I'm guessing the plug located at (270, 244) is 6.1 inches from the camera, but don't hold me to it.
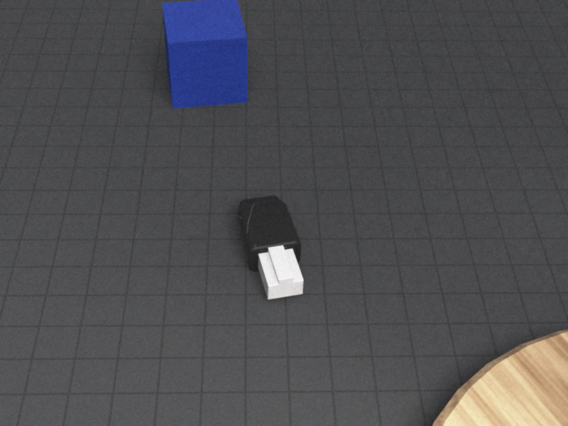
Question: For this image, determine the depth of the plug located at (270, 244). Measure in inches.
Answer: 11.7

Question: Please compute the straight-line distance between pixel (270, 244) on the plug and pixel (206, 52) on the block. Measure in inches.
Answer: 3.8

